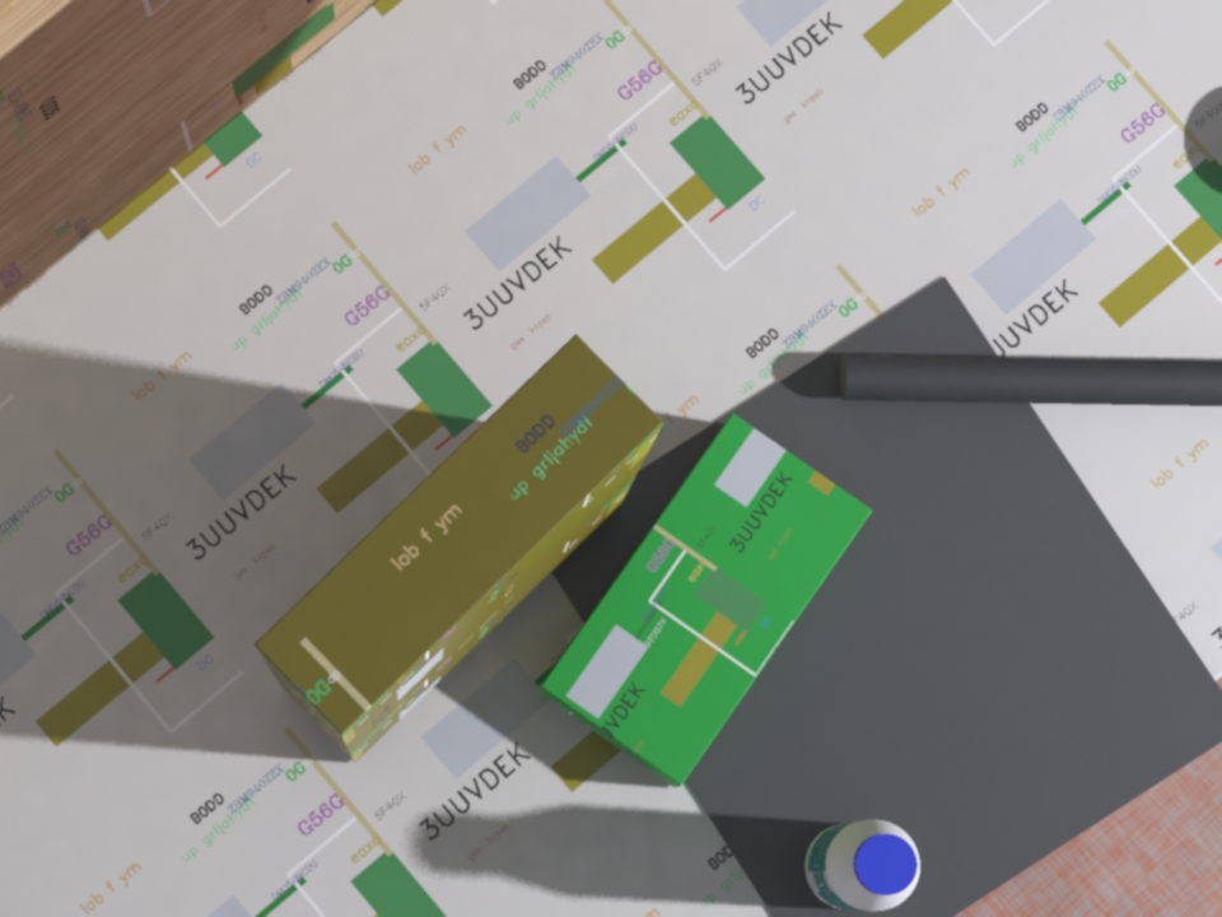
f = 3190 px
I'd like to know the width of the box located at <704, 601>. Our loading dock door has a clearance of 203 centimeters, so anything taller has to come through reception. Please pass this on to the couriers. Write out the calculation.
Distance from the camera ~ 168.8 cm
Edge pixels: (635, 552), (775, 650)
Size in the image = sqrt((775 - 635)**2 + (650 - 552)**2) = 171 px
Physical size = distance from the camera * size in the image / focal length = 168.8 * 171 / 3190 = 9.0 cm
